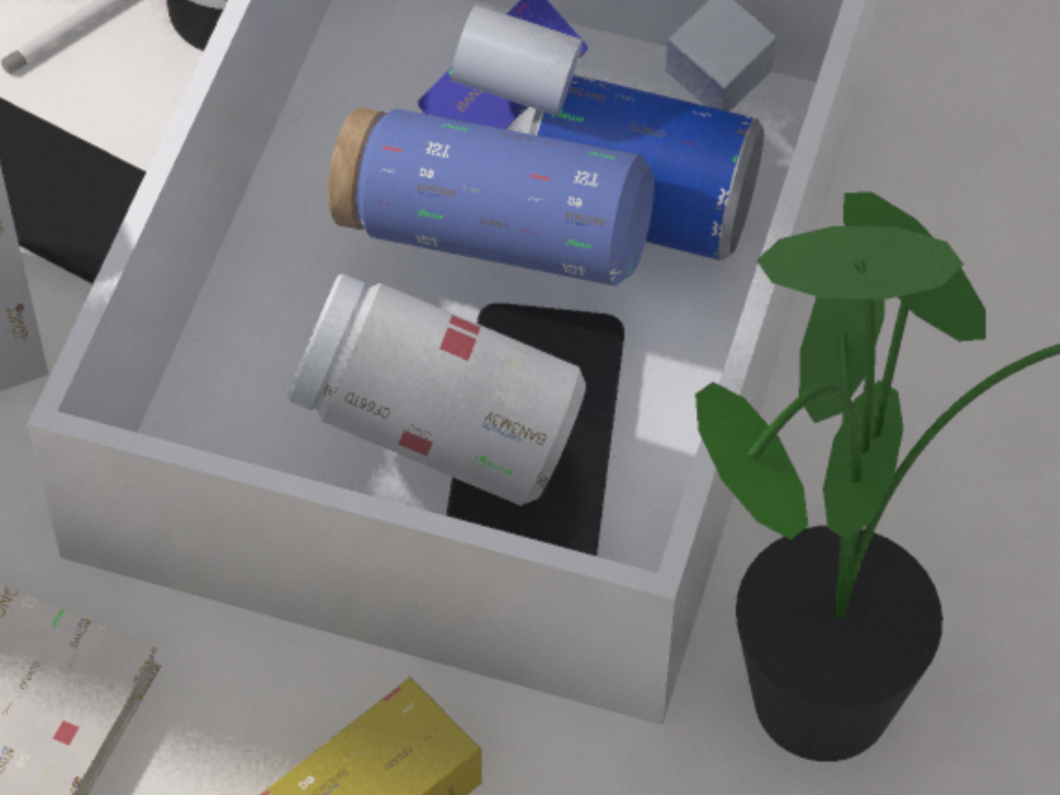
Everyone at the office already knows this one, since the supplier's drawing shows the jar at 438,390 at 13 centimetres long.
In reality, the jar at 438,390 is 7 centimetres wide.
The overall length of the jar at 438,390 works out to 13 centimetres.
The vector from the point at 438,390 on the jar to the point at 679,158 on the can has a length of 20 centimetres.
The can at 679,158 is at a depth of 151 centimetres.
